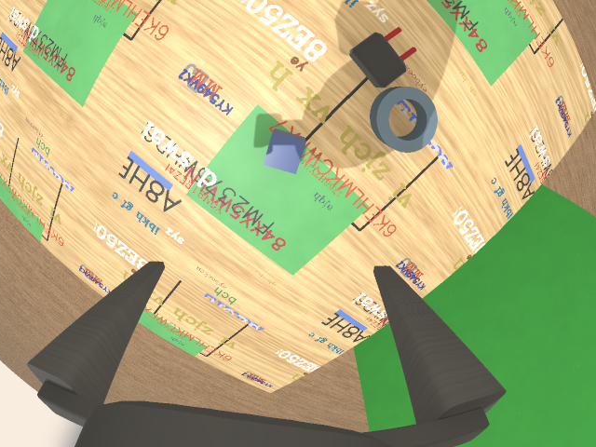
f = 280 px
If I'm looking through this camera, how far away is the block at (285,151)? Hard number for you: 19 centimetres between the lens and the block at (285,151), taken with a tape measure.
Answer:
19 centimetres.
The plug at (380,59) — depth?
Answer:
Approximately 16.4 centimetres.
